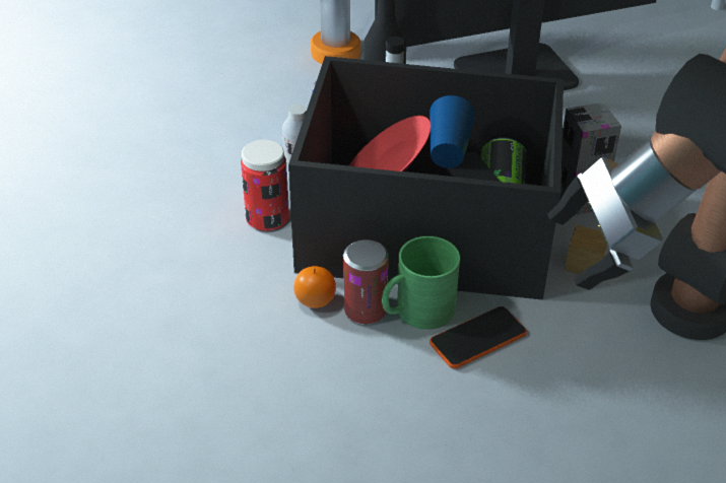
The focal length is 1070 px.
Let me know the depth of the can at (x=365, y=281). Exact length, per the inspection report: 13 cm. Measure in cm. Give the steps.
True size ≈ 13.0 cm, as given
Opposite edges: (366, 239), (366, 324)
Size in pixels = 324 − 239 = 85 px
Depth = focal length × true size / size in pixels = 1070 × 13.0 / 85 = 163.6 cm
